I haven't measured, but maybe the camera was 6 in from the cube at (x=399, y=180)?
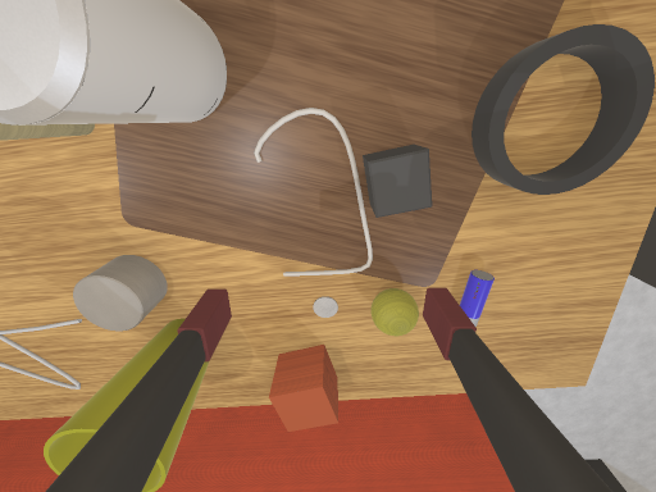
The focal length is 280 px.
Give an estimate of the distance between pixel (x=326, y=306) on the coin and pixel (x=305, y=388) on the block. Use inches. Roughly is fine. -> 3
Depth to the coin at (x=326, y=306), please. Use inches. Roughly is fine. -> 10
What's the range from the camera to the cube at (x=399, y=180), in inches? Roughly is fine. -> 7
